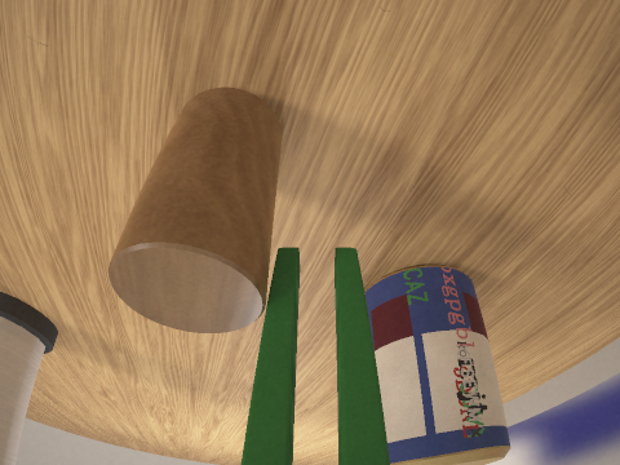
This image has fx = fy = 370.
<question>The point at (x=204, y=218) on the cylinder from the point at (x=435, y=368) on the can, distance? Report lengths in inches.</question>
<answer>5.1 inches</answer>
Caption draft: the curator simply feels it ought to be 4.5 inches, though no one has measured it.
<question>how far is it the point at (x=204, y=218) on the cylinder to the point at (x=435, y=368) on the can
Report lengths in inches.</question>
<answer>5.1 inches</answer>
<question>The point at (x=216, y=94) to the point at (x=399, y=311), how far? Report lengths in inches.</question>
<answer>5.4 inches</answer>
